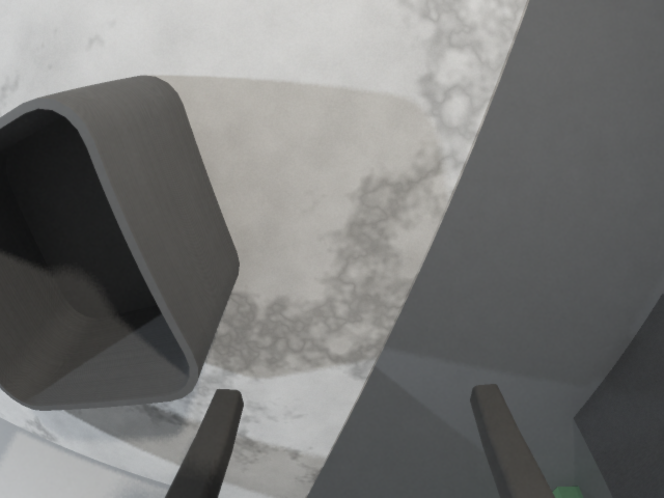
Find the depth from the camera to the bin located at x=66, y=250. Roughly 230 mm
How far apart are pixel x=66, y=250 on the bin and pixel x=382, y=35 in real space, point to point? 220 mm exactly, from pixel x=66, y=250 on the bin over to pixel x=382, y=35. 220 mm
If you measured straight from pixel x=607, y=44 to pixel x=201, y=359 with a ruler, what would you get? Roughly 1102 mm
